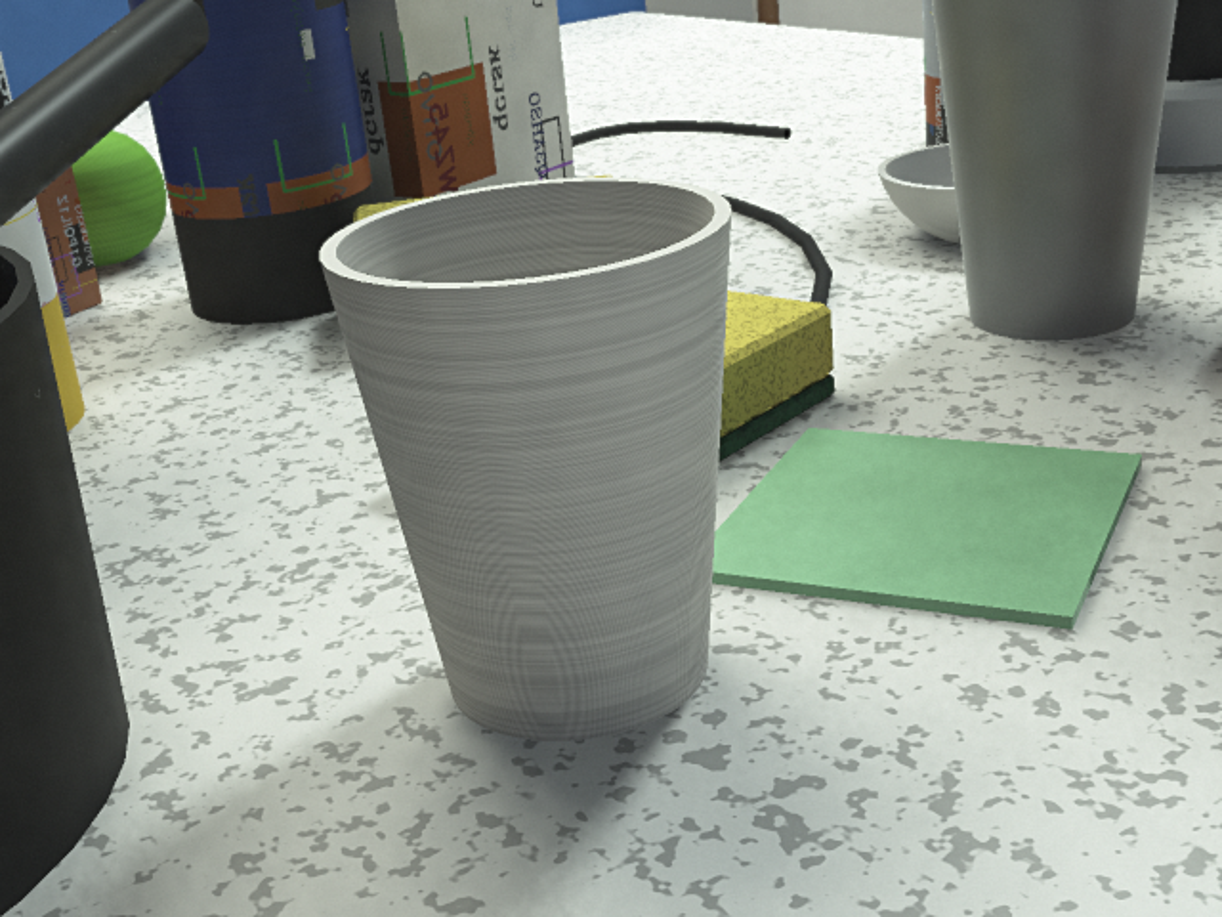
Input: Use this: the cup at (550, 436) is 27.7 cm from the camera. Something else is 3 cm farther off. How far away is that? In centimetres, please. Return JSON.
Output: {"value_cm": 30.7}
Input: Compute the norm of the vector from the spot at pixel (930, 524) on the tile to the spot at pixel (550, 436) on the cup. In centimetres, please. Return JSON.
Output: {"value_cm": 13.1}
